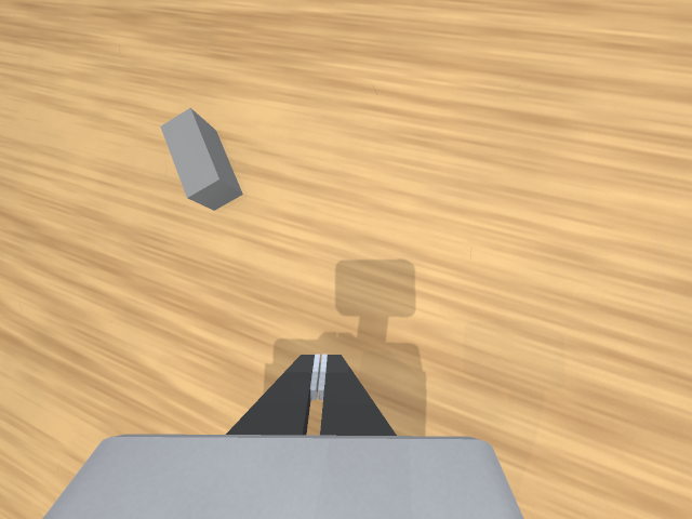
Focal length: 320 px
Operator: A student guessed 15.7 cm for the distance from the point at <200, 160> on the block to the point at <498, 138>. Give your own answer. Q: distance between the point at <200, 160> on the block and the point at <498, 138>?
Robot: 17.8 cm
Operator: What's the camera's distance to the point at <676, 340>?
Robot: 15.5 cm
